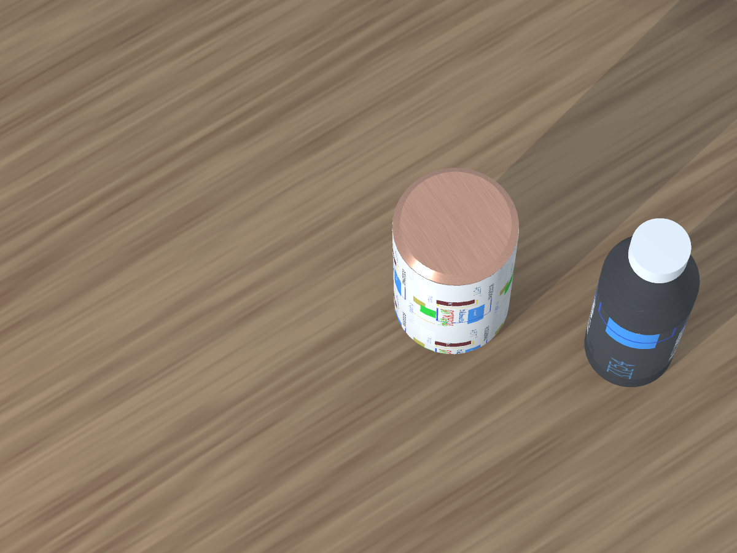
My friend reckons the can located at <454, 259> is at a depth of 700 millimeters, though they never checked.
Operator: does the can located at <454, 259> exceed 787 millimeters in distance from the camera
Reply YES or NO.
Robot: YES
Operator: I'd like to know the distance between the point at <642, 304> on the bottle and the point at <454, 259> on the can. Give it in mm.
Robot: 99
